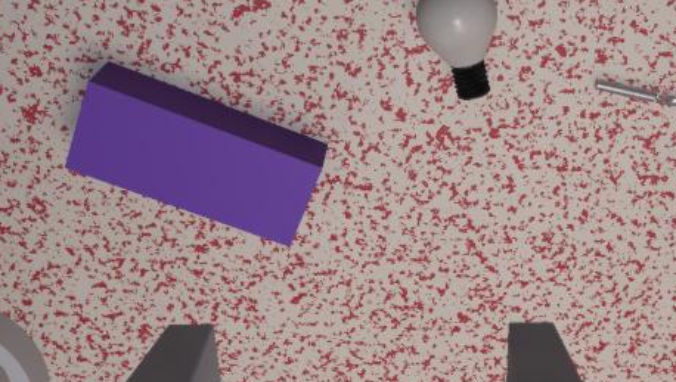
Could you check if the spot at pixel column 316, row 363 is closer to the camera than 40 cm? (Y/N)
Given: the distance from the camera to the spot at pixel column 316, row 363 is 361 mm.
Y
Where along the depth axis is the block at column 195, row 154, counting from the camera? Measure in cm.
30.1 cm
